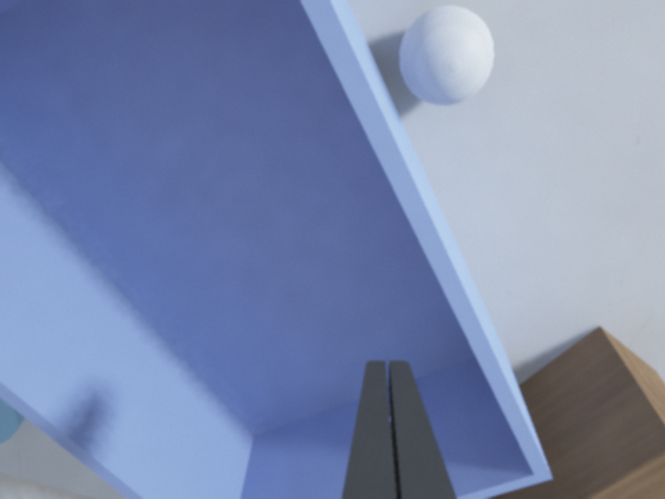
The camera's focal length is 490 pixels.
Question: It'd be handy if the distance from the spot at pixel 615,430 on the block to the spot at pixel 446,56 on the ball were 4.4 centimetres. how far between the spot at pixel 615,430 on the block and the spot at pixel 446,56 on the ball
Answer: 19.3 centimetres

